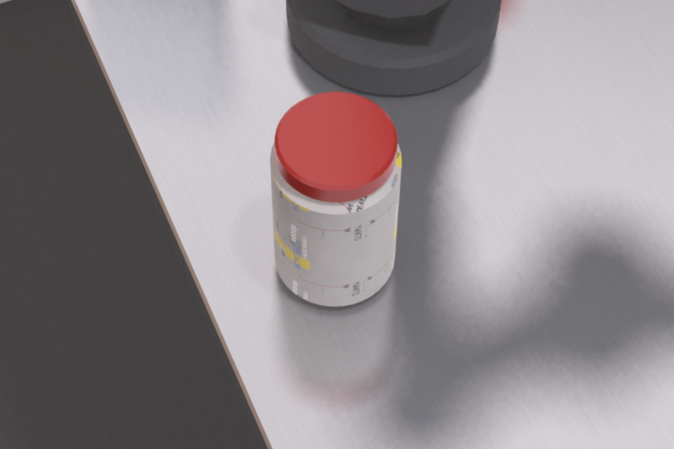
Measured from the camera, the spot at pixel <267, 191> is 964 millimetres away.
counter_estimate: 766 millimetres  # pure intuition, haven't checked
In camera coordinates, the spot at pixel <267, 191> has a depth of 964 millimetres.
